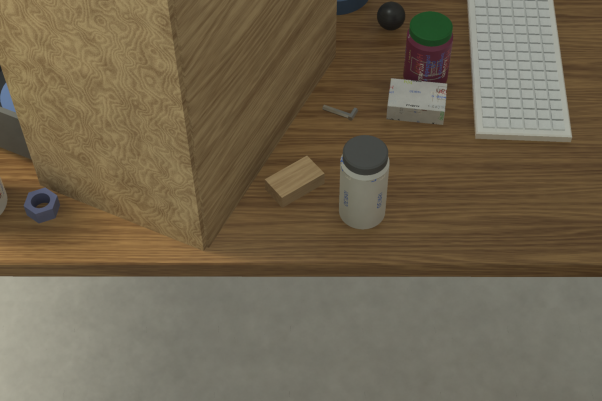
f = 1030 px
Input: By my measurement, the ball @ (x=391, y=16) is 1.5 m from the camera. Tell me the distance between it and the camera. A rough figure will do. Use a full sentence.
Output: The camera depth at the ball @ (x=391, y=16) is 1.5 m.
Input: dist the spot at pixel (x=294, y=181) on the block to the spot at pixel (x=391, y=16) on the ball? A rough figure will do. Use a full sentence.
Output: As the crow flies, the spot at pixel (x=294, y=181) on the block to the spot at pixel (x=391, y=16) on the ball is 0.3 m.
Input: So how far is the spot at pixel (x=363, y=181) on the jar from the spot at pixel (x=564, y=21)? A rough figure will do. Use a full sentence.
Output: The spot at pixel (x=363, y=181) on the jar and the spot at pixel (x=564, y=21) are 0.5 m apart.
